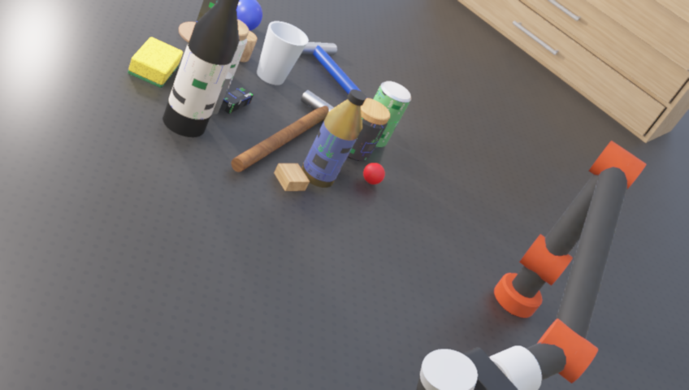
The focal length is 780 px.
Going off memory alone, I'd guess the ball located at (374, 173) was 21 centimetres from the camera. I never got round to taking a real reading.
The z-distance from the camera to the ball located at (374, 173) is 144 centimetres.
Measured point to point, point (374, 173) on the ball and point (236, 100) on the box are 29 centimetres apart.
